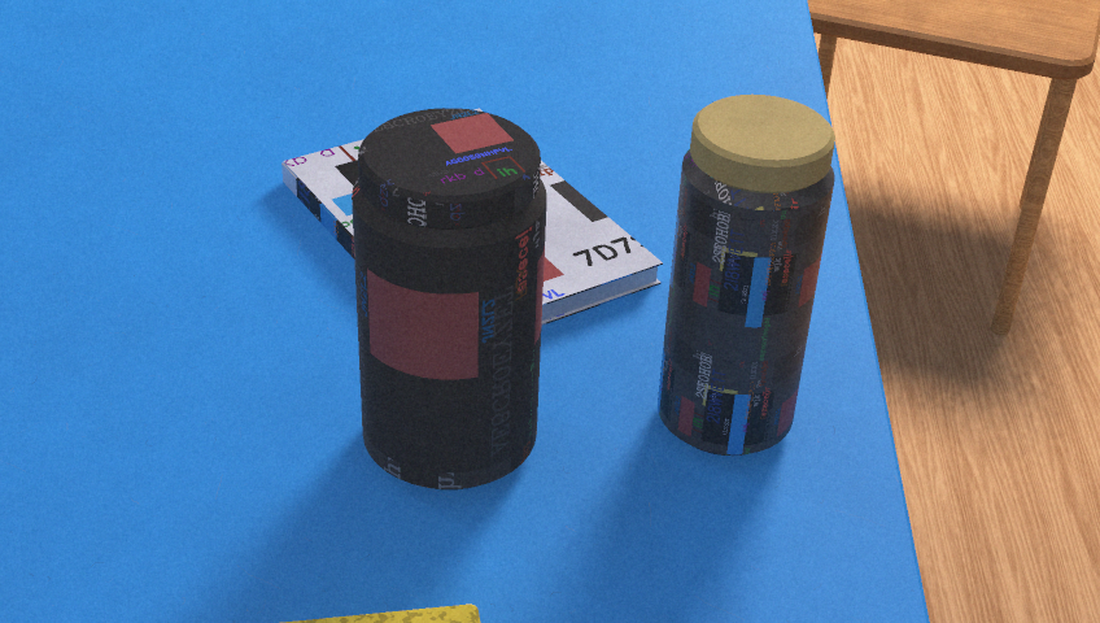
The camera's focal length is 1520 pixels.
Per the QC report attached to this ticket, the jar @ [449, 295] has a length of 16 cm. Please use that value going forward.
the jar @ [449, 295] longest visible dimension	16 cm.
